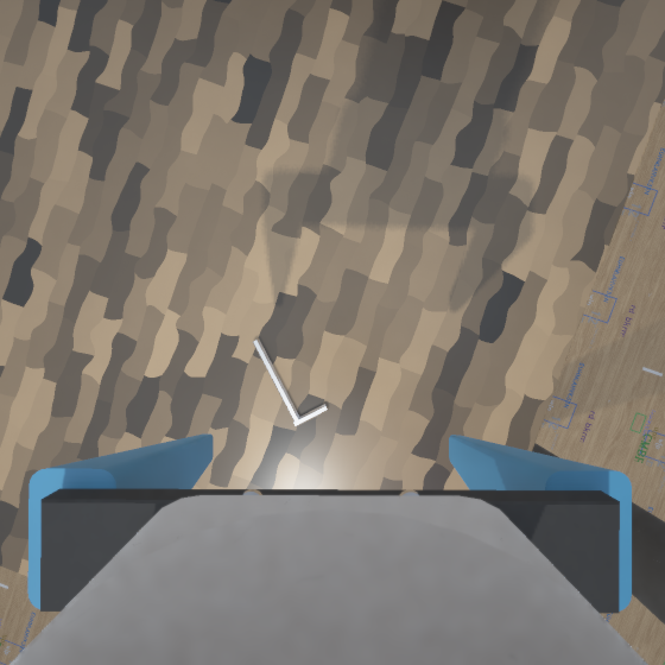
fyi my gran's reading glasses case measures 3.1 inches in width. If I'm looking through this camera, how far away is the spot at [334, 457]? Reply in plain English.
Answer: Relative to the camera, the spot at [334, 457] sits at a depth of 9.1 inches.
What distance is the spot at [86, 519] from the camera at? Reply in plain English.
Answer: In camera coordinates, the spot at [86, 519] has a depth of 2.8 inches.
